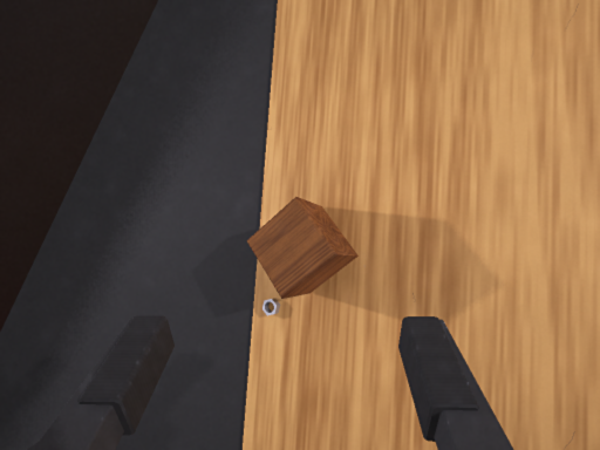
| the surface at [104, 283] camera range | 0.3 m |
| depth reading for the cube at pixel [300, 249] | 0.17 m |
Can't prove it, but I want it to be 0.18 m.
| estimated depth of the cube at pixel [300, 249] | 0.17 m |
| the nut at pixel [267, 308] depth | 0.22 m |
